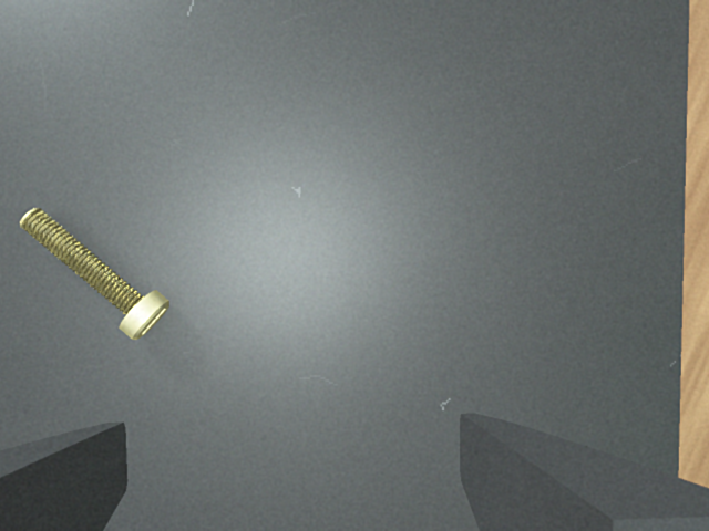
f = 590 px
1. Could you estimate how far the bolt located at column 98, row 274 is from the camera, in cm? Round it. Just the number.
17
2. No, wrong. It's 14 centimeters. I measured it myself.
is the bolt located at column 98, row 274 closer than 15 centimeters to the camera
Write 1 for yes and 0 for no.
1
